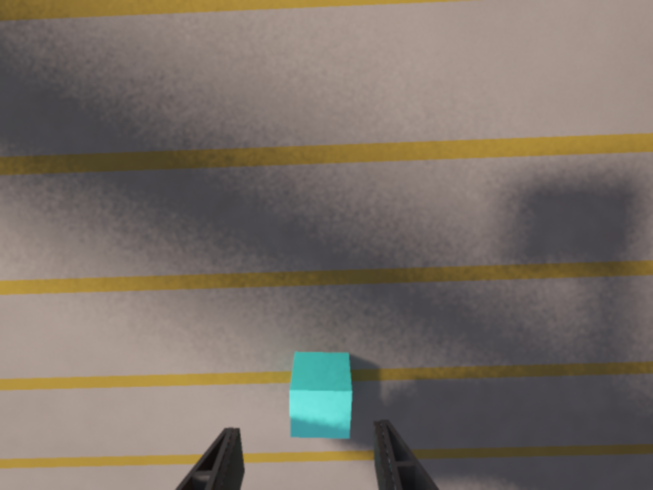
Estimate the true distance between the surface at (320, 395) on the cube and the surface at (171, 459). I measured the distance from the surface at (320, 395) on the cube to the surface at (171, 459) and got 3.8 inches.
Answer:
3.8 inches.
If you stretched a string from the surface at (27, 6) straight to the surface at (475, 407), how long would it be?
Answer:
Roughly 8.7 inches.
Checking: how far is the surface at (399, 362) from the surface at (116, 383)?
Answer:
Roughly 4.9 inches.
